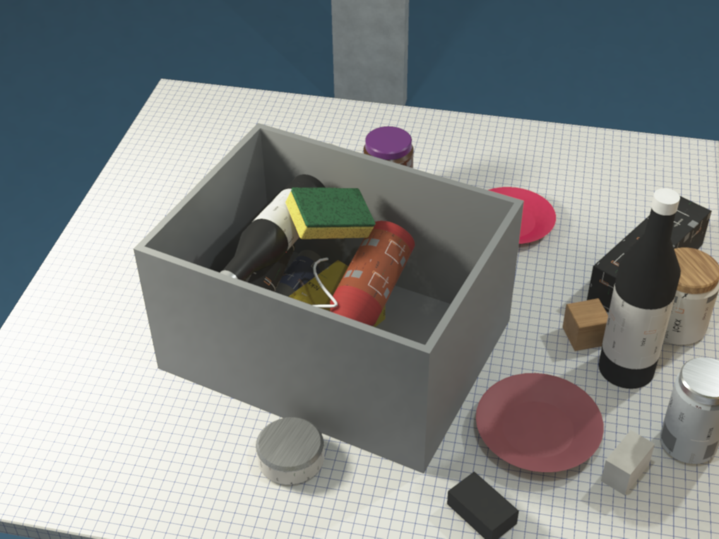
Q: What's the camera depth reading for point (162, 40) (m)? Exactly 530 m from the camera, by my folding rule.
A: Roughly 3.78 m. The 530 m figure must have the wrong number or unit.
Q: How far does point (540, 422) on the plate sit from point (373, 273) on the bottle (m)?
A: 0.29 m
